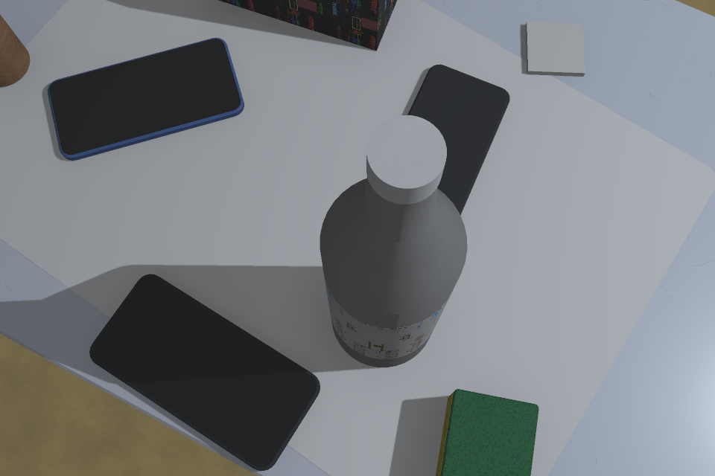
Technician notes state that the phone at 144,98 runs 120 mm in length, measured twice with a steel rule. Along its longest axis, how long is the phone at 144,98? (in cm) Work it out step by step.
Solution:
Real span = 12.0 cm (your figure)
There's nothing to calculate: the length is 12.0 cm.
